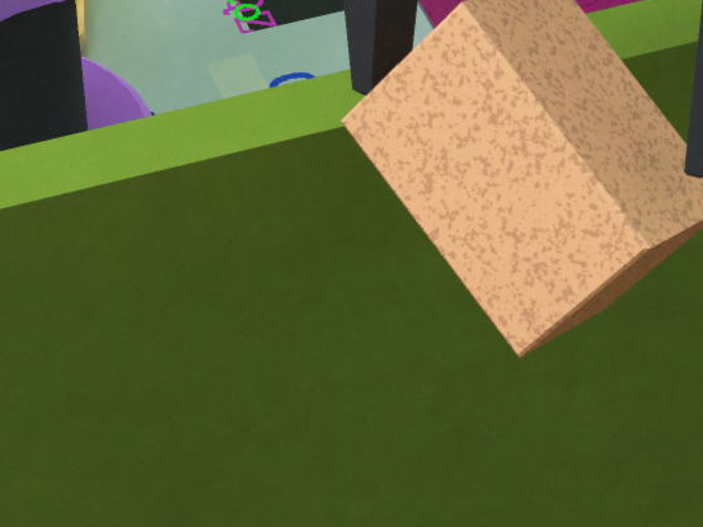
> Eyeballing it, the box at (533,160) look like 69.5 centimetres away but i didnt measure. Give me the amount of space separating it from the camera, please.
roughly 54.3 centimetres
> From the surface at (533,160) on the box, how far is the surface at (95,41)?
roughly 50.2 centimetres
